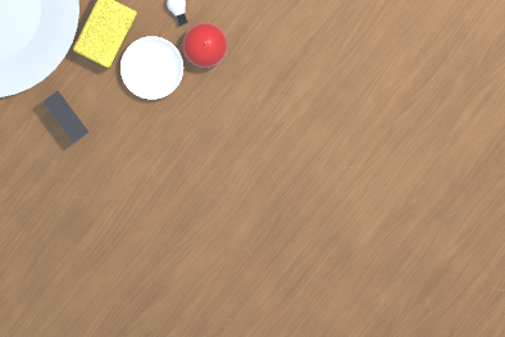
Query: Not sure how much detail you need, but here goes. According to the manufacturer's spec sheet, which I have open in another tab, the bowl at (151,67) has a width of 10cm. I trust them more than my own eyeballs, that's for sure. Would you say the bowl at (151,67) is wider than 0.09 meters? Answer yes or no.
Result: Yes
